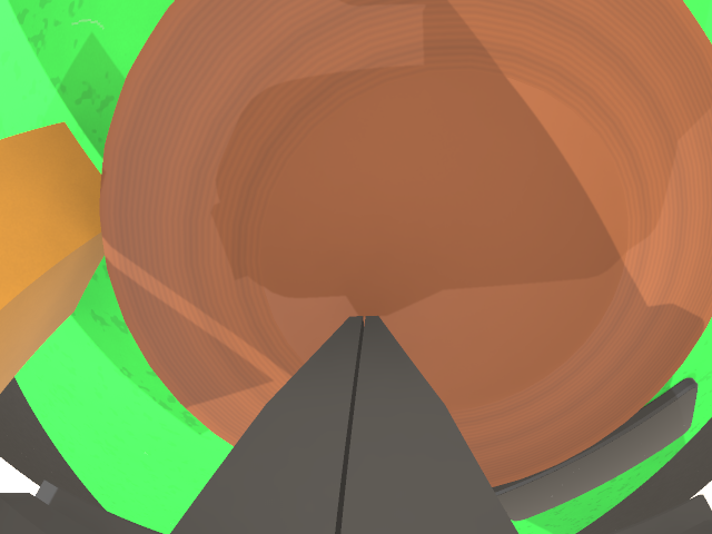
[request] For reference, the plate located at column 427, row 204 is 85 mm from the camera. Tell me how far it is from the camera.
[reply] 85 mm
